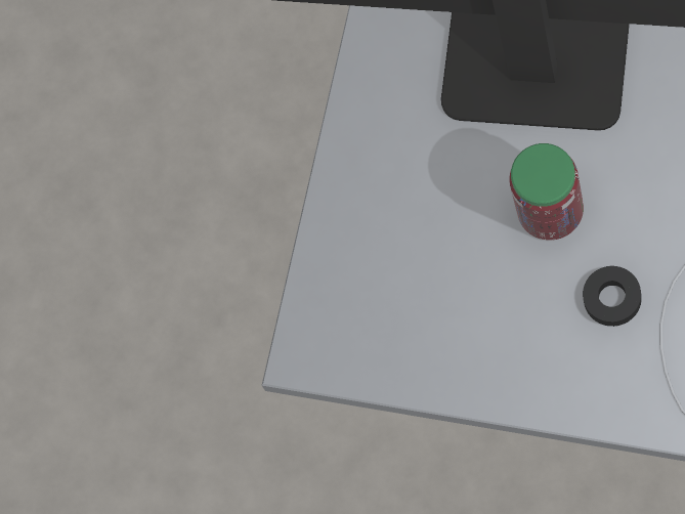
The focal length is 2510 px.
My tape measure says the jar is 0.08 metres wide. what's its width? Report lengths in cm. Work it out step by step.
Actual size = 8.0 cm (from the question)
Answer: 8.0 cm
